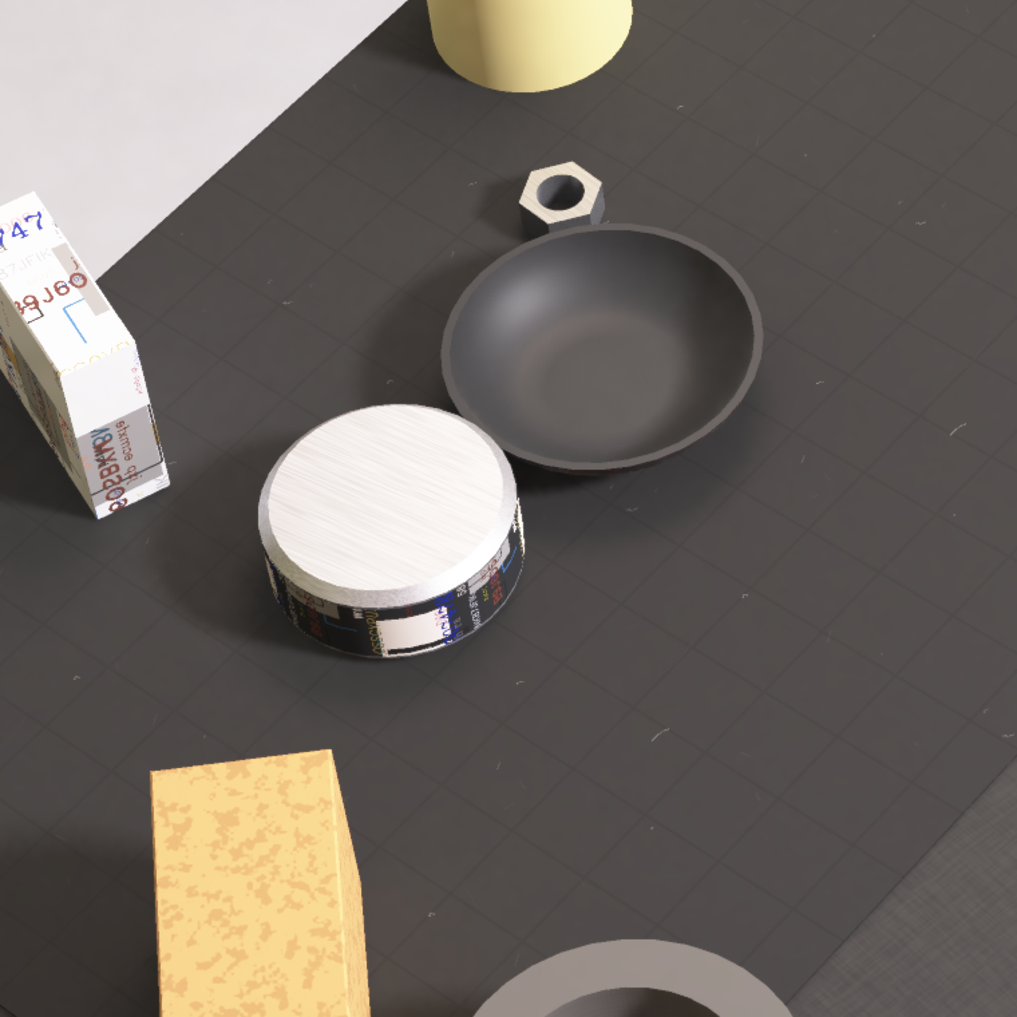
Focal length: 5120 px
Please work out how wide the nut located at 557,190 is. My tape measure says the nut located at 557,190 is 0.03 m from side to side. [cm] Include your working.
Actual span ~ 3.0 cm (from the question)
Answer: 3.0 cm
